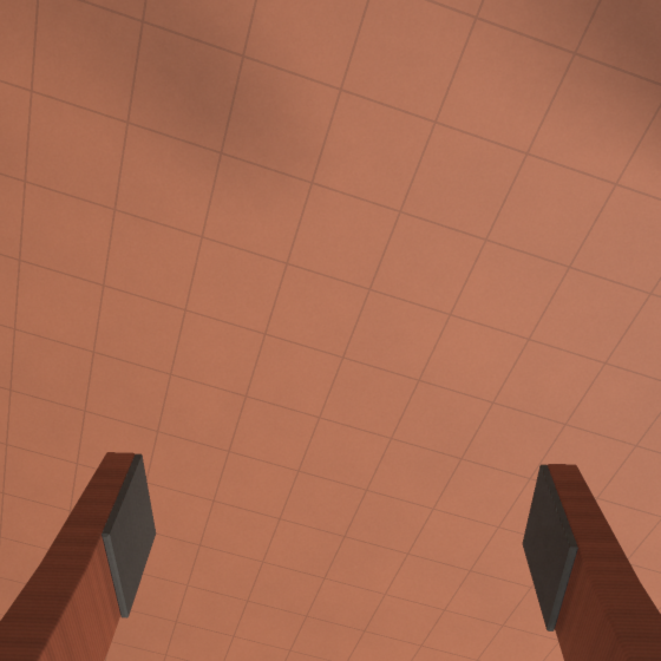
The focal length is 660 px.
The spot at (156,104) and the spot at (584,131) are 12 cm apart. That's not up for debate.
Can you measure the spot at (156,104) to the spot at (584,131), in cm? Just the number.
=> 12
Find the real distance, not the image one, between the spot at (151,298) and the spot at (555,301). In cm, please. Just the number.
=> 13.1
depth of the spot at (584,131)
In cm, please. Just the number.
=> 18.2
